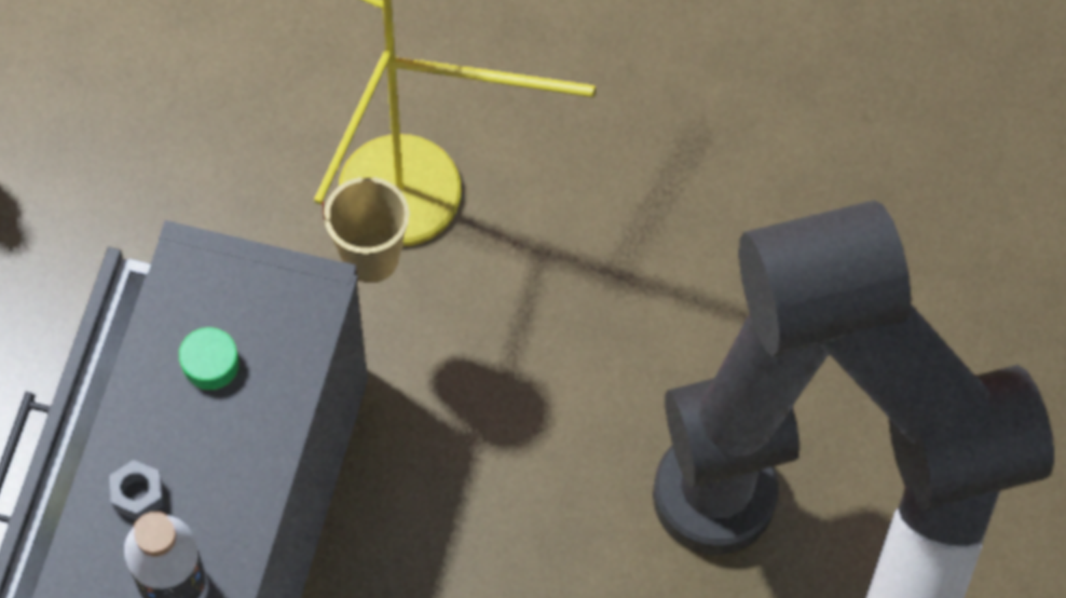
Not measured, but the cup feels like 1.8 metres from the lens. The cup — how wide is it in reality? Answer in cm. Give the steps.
Depth ≈ 204.0 cm
Edges: (328, 230), (405, 230)
Span in pixels = 405 − 328 = 77 px
Focal length ≈ 2430 px
Physical span = depth × span in pixels ÷ focal length = 204.0 × 77 ÷ 2430 = 6.5 cm
